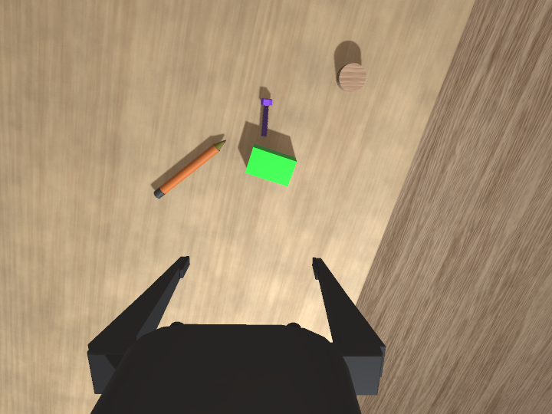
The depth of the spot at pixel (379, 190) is 471 mm.
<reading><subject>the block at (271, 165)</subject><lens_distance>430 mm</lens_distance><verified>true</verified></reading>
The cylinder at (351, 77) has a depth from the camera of 401 mm.
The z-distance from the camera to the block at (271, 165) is 430 mm.
